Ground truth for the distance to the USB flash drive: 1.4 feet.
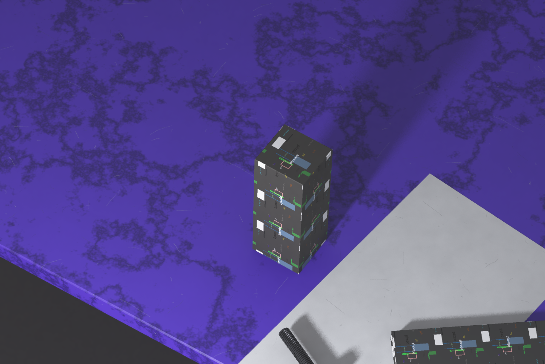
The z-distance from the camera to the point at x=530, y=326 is 10.4 feet.
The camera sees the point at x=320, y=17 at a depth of 11.5 feet.
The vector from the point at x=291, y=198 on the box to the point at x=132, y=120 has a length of 1.2 feet.
